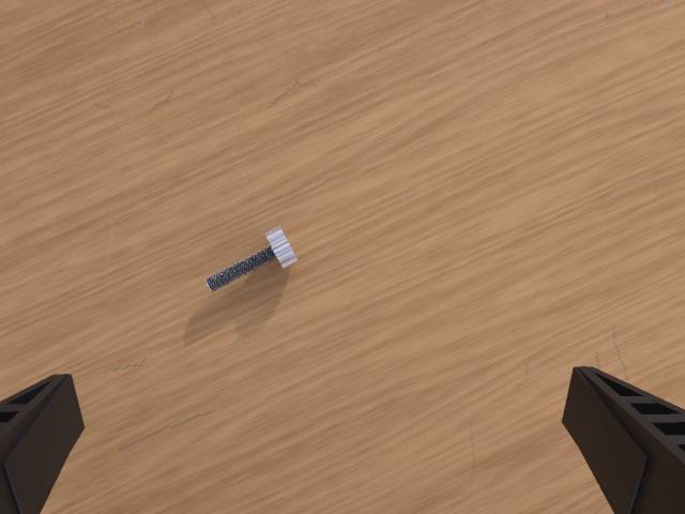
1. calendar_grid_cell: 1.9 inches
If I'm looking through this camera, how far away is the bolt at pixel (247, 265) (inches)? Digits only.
5.8
